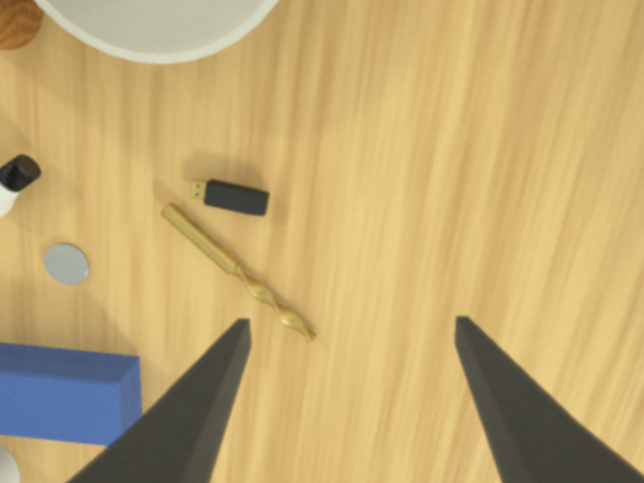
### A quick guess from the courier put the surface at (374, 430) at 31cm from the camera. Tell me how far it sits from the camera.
Roughly 25.9cm.

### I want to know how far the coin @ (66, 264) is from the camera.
Roughly 24.1cm.

